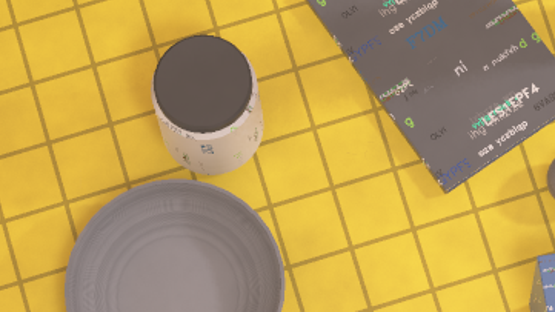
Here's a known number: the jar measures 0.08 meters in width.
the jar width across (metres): 0.08
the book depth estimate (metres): 2.55
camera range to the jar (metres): 2.41
